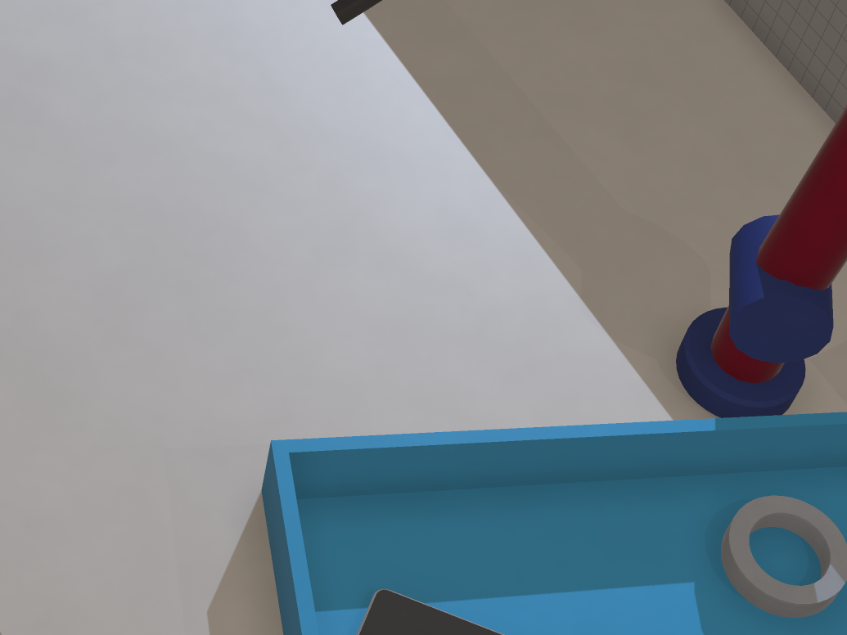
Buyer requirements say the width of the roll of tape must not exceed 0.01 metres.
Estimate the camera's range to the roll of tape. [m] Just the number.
1.52
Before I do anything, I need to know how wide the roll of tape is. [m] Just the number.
0.11
